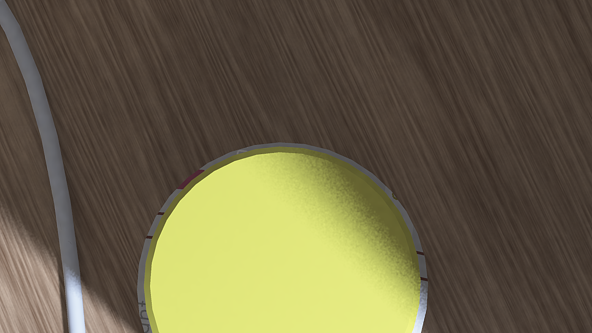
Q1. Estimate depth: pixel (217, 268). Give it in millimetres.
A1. 529 millimetres

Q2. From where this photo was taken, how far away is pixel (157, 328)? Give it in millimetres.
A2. 527 millimetres

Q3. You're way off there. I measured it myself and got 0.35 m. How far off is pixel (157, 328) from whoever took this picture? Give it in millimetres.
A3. 350 millimetres

